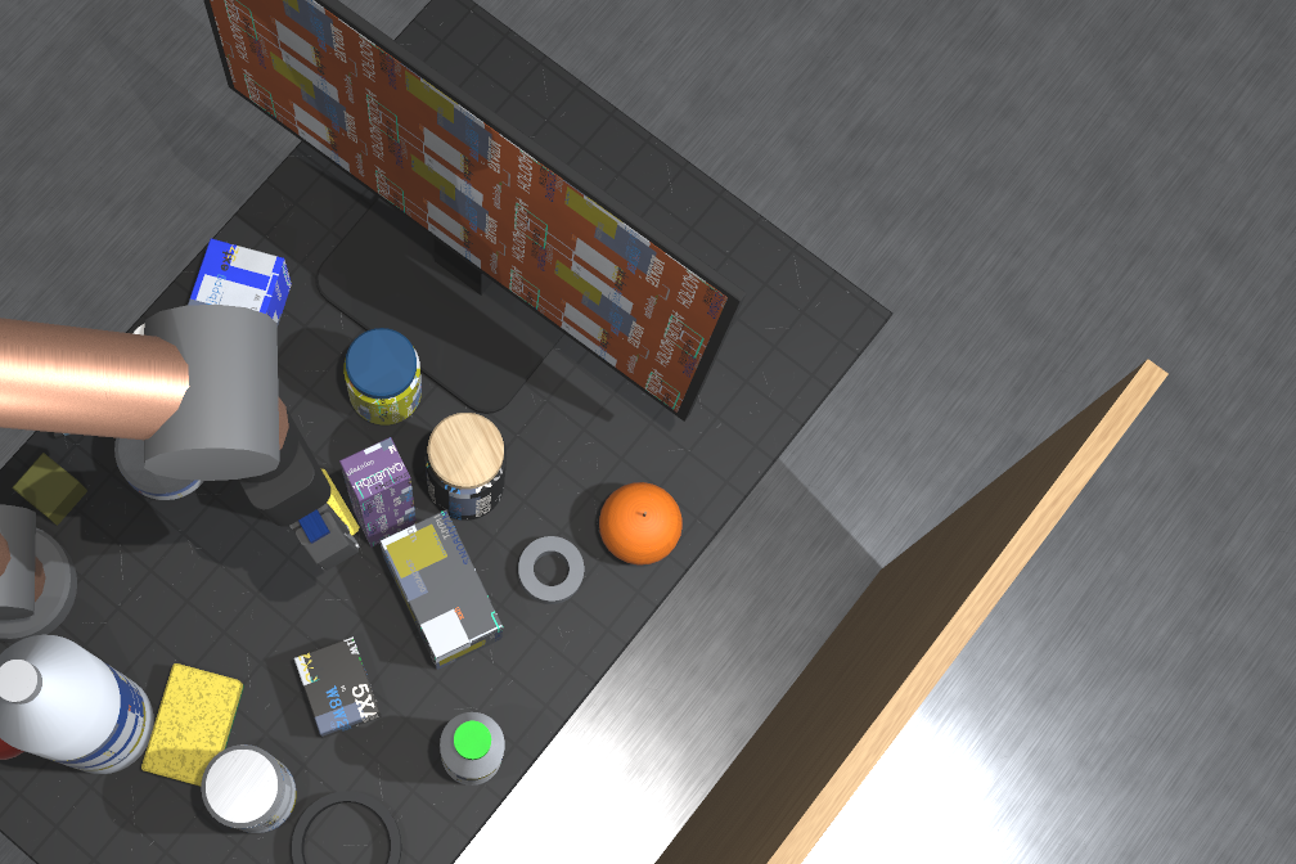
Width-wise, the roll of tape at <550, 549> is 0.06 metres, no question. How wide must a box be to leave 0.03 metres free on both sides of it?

It works out to 0.12 metres.

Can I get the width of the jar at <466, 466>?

0.07 metres

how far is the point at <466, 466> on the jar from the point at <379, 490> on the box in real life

Straight line: 0.1 metres.

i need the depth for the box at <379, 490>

1.47 metres from the camera.

